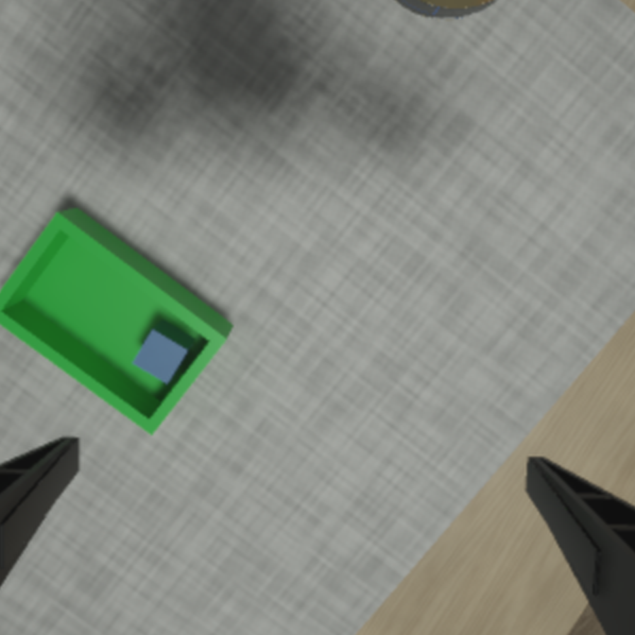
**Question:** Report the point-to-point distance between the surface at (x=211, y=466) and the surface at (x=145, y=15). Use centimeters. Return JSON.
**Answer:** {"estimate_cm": 26.5}

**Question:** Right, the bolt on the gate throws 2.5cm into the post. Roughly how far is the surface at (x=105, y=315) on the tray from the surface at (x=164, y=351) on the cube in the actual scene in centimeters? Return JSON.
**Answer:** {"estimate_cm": 4.8}

